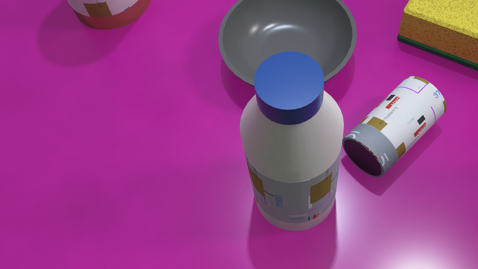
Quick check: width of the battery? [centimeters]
~3.2 cm.

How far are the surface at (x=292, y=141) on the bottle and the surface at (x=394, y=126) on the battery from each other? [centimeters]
~10.4 cm.

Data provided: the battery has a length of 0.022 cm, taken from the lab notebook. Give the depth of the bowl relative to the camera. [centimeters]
~39.5 cm.

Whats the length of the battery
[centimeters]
That 0.022 cm doesn't fit this picture. I'd estimate 6.8 cm.

